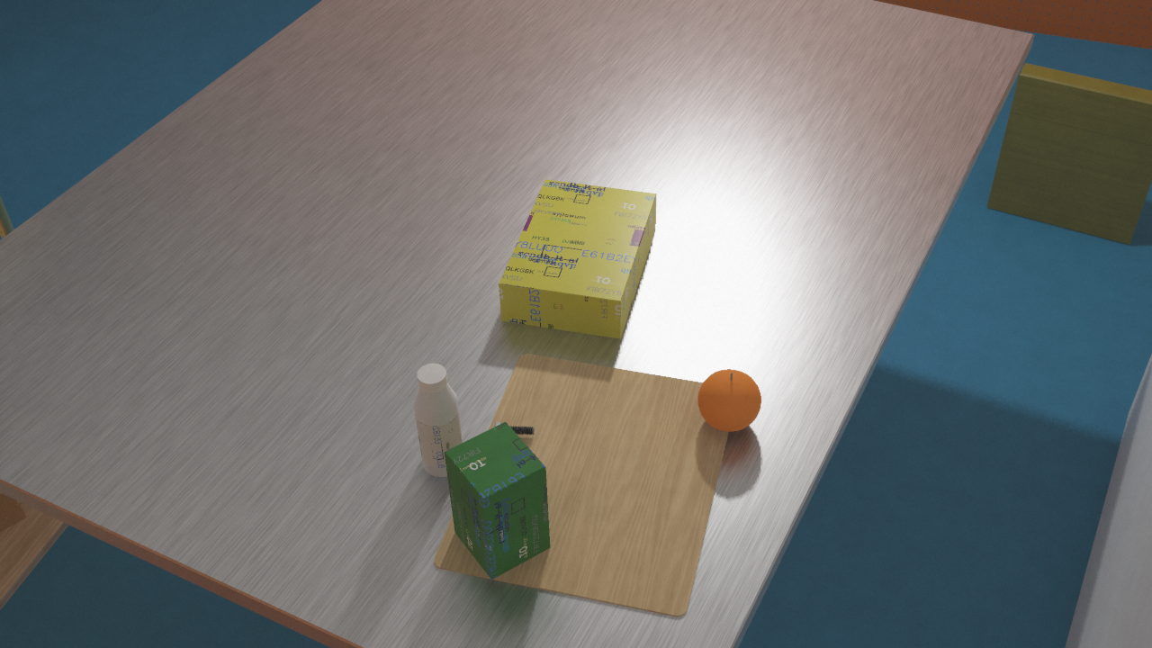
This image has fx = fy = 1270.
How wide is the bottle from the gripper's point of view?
The bottle measures 0.04 m across.

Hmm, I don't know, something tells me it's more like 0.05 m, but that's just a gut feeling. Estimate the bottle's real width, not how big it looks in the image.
In reality, the bottle is 0.04 m wide.

